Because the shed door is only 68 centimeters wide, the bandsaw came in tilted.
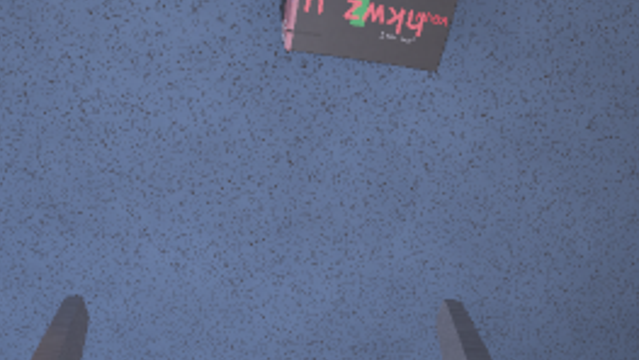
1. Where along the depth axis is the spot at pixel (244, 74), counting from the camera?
The depth is 27.9 centimeters.
